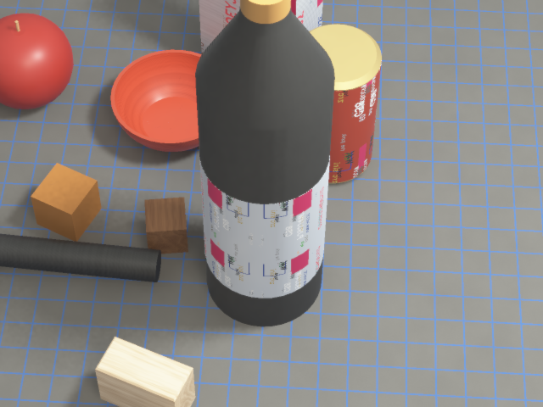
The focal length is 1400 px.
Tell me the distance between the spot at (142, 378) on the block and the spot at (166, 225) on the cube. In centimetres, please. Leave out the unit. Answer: 14.1
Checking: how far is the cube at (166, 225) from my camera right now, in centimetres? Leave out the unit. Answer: 105.8
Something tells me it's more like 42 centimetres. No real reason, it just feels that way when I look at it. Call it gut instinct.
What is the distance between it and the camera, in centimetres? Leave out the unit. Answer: 105.8
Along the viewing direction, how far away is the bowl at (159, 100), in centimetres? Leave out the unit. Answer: 116.5
